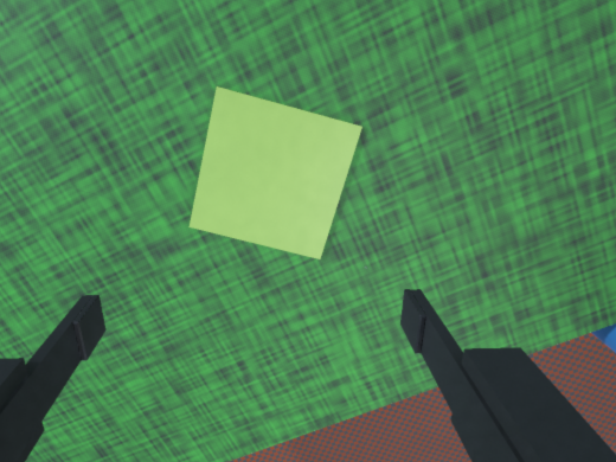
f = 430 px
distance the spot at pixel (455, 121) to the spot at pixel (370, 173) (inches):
2.7
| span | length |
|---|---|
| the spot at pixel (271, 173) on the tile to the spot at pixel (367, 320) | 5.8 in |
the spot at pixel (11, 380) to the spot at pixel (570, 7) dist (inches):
14
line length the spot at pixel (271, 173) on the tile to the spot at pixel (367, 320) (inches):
5.8
